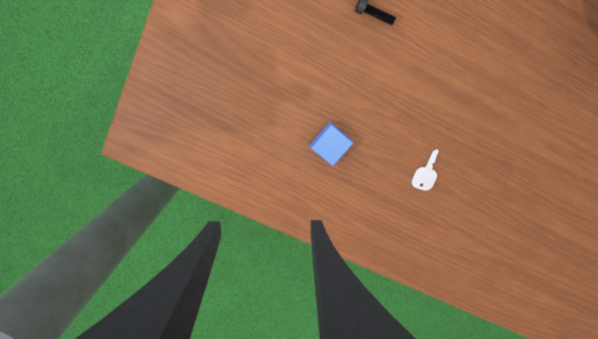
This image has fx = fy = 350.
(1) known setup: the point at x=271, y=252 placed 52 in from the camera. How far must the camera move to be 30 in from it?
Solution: 22 in.
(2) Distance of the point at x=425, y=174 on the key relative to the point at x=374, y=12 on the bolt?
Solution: 6.3 in.
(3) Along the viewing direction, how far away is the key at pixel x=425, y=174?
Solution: 13.9 in.
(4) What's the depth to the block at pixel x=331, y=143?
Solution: 12.9 in.
